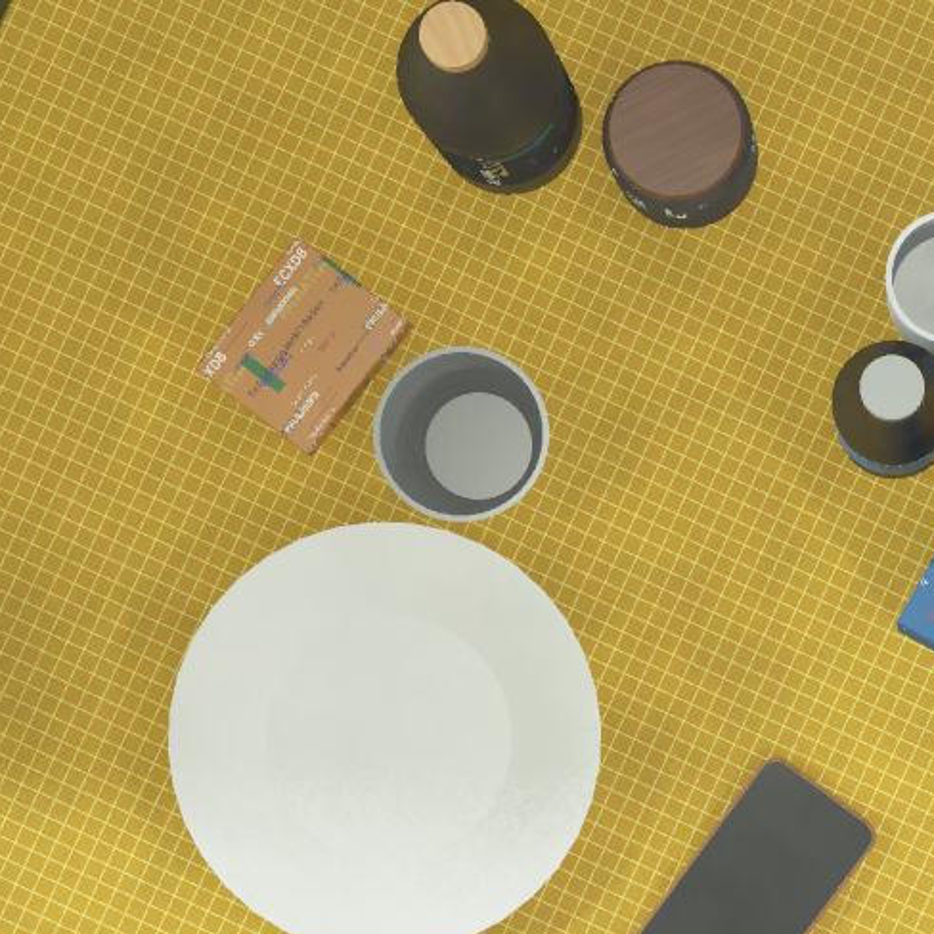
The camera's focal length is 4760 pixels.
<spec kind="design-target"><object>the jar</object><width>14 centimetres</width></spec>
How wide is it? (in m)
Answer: About 0.07 m
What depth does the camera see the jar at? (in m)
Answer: About 2.34 m
